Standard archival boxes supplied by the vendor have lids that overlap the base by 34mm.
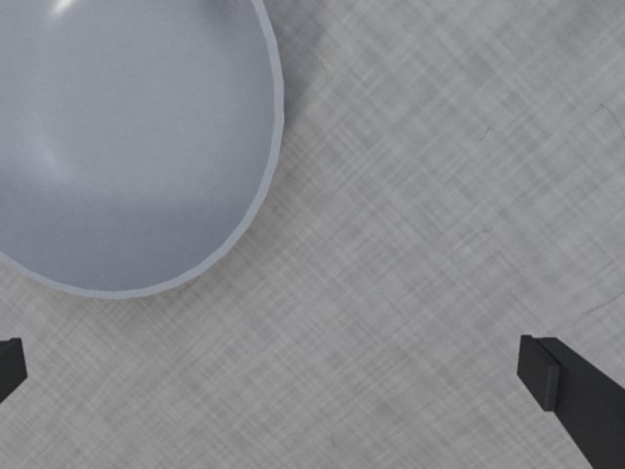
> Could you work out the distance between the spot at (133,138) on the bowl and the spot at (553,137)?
Roughly 162mm
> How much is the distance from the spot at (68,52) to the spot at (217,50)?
Roughly 64mm
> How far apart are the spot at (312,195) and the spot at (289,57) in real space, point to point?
Roughly 54mm
